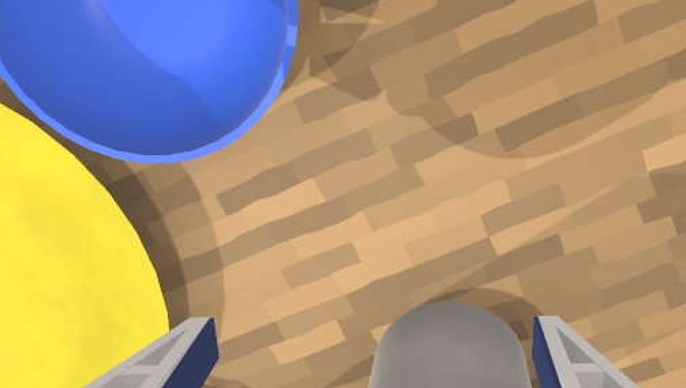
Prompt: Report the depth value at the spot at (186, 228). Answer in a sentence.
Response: The spot at (186, 228) sits 272 millimetres from the camera.

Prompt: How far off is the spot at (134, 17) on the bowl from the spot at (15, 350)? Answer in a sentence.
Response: As the crow flies, the spot at (134, 17) on the bowl to the spot at (15, 350) is 160 millimetres.

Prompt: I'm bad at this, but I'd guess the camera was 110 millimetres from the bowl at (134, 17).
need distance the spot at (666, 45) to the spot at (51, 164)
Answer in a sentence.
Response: From the spot at (666, 45) to the spot at (51, 164) it is 234 millimetres.

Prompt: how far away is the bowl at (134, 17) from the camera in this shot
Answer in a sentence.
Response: Seen from the camera, the bowl at (134, 17) lies at a depth of 246 millimetres.

